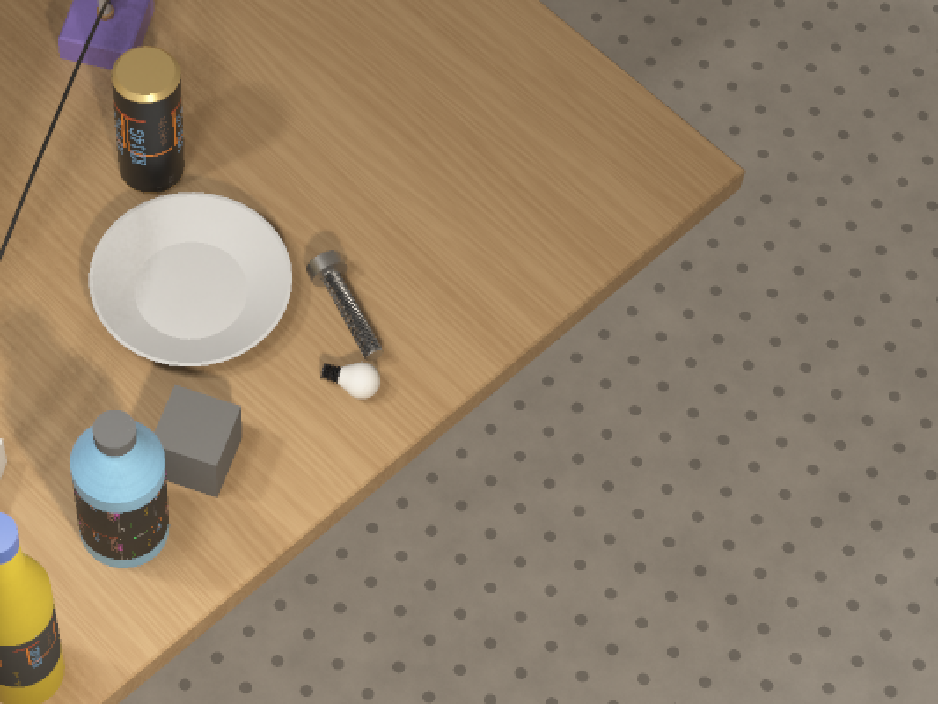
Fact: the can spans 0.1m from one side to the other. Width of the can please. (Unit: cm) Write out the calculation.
Physical size = 10.0 cm (as stated)
No estimate is needed, so the answer is 10.0 cm.
